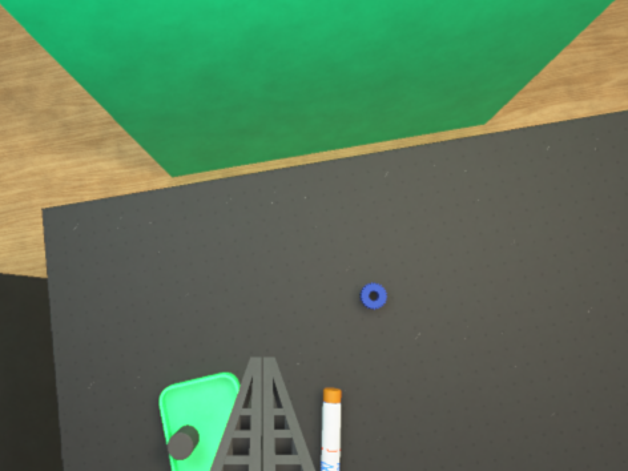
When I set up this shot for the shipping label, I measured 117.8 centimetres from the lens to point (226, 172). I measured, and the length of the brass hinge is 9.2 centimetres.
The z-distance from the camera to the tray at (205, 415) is 44.5 centimetres.
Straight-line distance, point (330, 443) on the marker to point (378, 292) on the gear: 16 centimetres.
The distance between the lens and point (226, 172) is 117.8 centimetres.
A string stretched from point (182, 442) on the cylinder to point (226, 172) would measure 86.1 centimetres.
